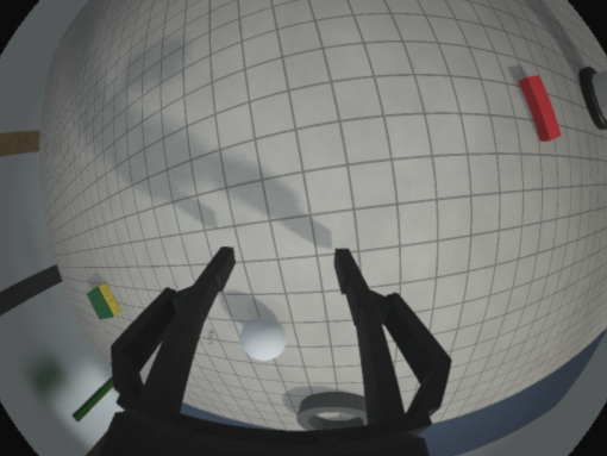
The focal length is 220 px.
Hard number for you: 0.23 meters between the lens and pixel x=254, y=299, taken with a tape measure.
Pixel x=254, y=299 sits 0.23 meters from the camera.
